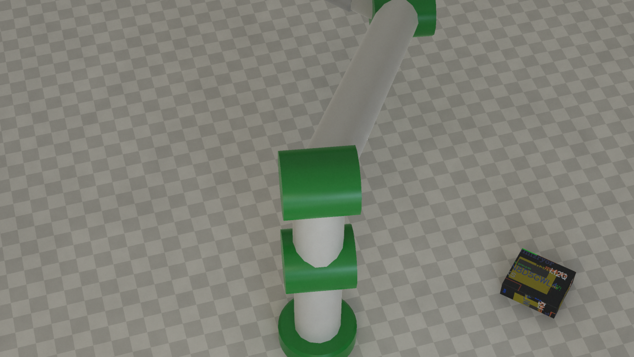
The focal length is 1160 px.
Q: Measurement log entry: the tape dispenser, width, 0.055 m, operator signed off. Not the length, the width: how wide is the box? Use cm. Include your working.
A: Distance from the camera ≈ 166.1 cm
Edge pixels: (510, 270), (565, 295)
Span in the image = √((565 − 510)² + (295 − 270)²) = 60 px
Real span = distance from the camera × span in the image ÷ focal length = 166.1 × 60 ÷ 1160 = 8.6 cm
